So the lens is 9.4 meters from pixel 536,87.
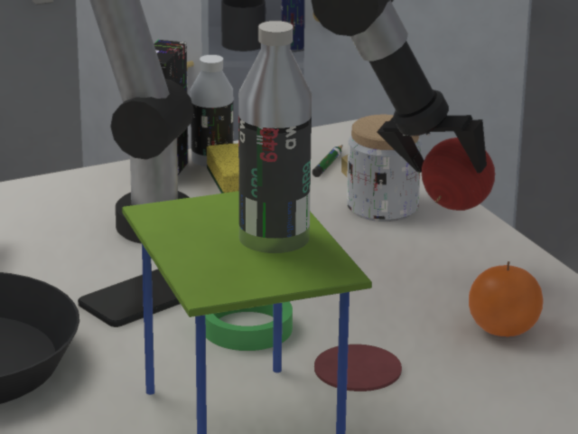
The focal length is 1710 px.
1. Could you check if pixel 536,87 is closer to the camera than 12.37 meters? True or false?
true
